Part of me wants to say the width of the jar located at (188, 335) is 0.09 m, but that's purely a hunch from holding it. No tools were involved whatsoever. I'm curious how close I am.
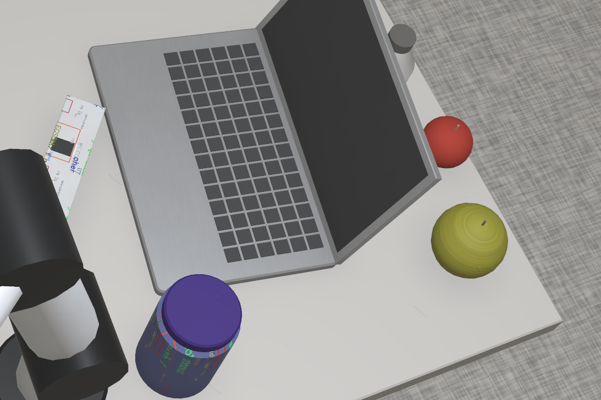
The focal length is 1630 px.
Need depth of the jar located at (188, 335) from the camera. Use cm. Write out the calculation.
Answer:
Real size ≈ 8.0 cm
Edges: (152, 315), (225, 357)
Apparent size = √((225 − 152)² + (357 − 315)²) = 84 px
Distance from the camera = focal length × real size / apparent size = 1630 × 8.0 / 84 = 155.2 cm
